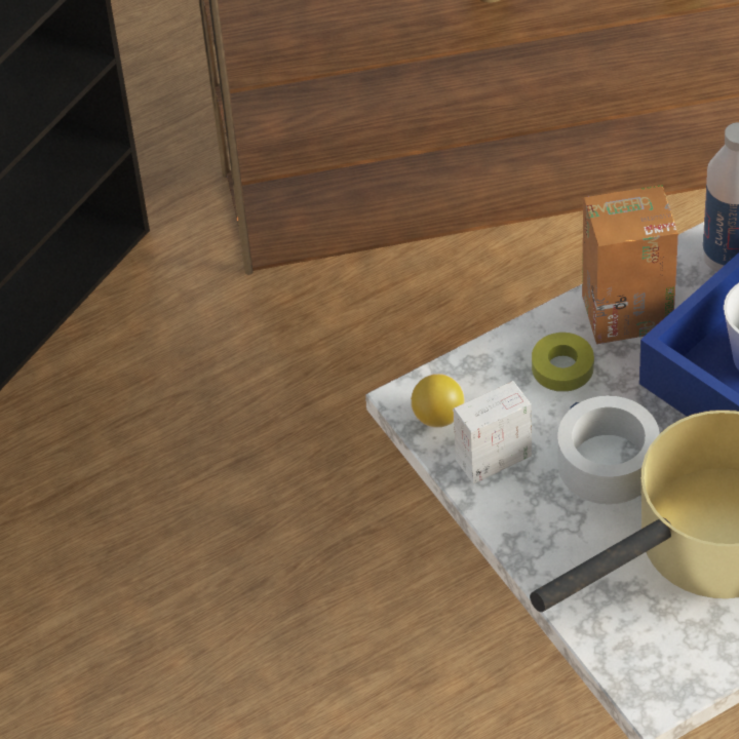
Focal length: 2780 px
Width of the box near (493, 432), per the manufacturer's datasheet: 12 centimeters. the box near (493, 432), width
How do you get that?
Physical size = 12.0 cm, as given
Answer: 12.0 cm
